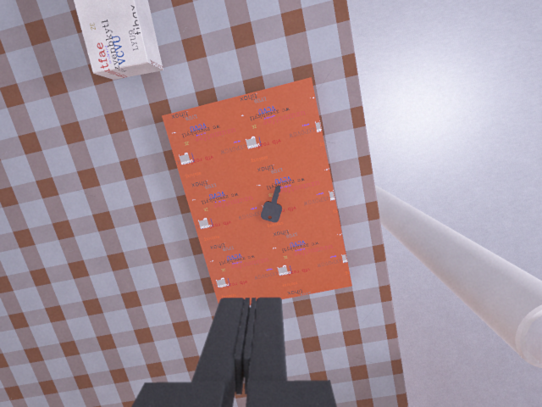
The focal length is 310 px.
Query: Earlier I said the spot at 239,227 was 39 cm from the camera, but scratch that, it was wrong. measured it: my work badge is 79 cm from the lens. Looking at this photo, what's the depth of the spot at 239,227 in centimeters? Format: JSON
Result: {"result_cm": 34.3}
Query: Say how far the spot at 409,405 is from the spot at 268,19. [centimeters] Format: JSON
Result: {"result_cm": 157.1}
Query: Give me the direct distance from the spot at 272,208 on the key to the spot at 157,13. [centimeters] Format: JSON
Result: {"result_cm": 23.1}
